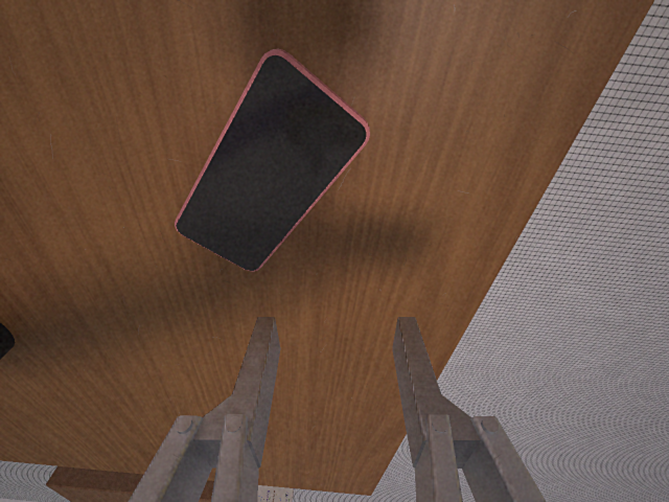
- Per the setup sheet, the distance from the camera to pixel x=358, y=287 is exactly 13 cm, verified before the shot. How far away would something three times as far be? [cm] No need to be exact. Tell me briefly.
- Going by the figure you gave, it's 39 cm.
